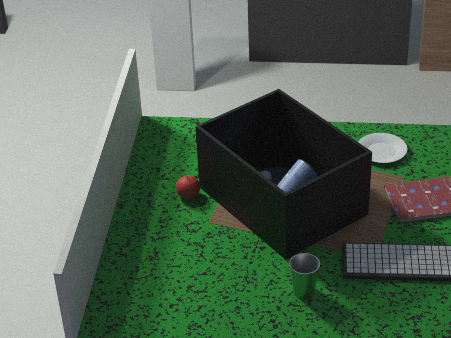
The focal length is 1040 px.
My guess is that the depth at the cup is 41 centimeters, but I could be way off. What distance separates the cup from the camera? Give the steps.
Physical size ≈ 11.6 cm
Opposite edges: (298, 297), (306, 253)
Size in pixels = sqrt((306 - 298)^2 + (297 - 253)^2) = 45 px
Depth = focal length * physical size / size in pixels = 1040 * 11.6 / 45 = 268.1 cm
